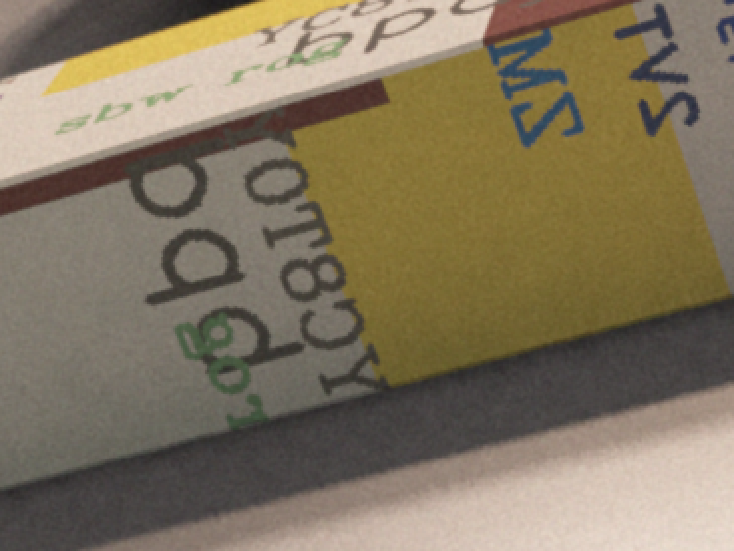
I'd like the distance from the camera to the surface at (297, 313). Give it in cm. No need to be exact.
~38 centimetres
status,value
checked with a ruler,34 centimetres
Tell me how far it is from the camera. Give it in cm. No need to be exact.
34 centimetres
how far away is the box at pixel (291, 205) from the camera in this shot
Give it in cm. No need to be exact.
~34 centimetres
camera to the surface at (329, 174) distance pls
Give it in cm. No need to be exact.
~33 centimetres
